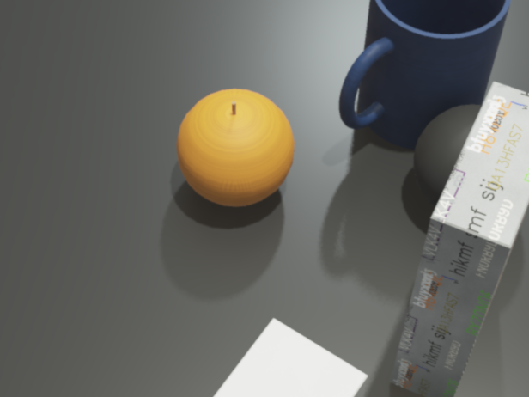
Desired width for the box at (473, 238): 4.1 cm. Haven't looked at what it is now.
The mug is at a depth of 61 cm.
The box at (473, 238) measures 3.6 cm across.
